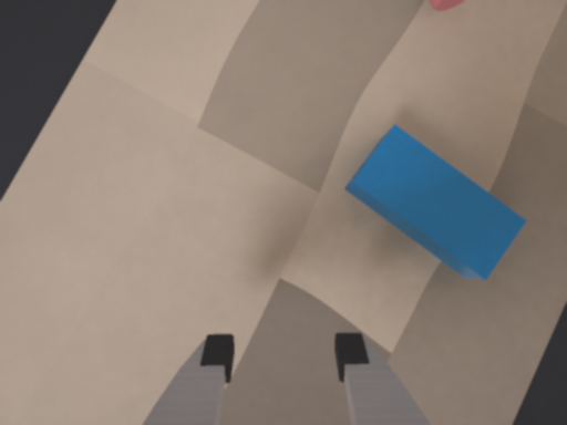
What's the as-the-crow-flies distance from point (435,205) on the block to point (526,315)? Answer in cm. 6.2 cm
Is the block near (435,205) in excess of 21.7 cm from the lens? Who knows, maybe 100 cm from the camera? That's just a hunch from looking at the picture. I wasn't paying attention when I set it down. No
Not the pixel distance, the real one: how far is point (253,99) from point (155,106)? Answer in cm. 3.9 cm
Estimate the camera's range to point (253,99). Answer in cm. 19.6 cm
